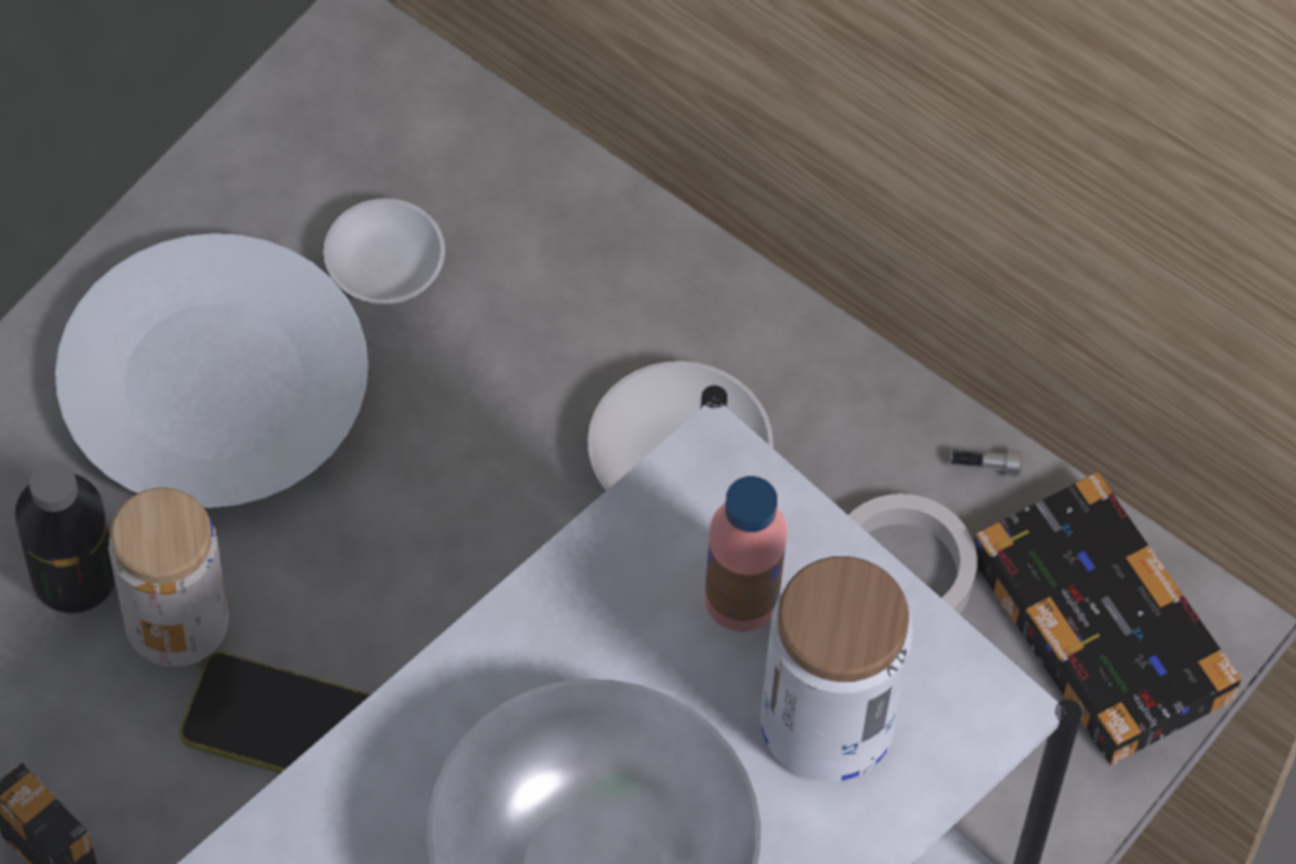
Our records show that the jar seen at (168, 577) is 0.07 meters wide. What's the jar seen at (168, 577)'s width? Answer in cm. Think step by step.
Actual size ~ 7.0 cm (as stated)
So the width is 7.0 cm.
